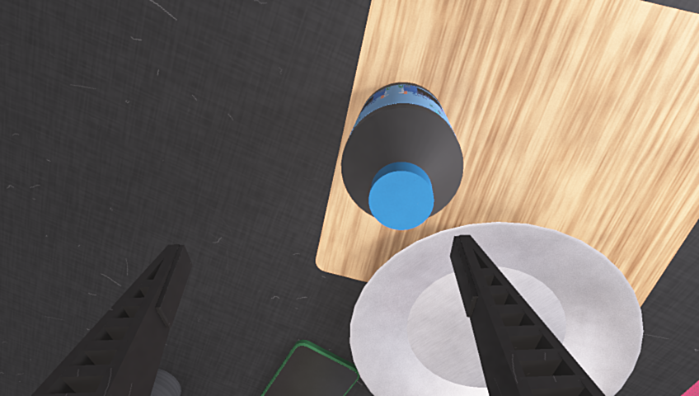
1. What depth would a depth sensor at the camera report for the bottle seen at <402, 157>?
Around 19.9 cm
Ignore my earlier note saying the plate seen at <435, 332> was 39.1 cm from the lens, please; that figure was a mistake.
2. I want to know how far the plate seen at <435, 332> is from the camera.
Around 39.5 cm
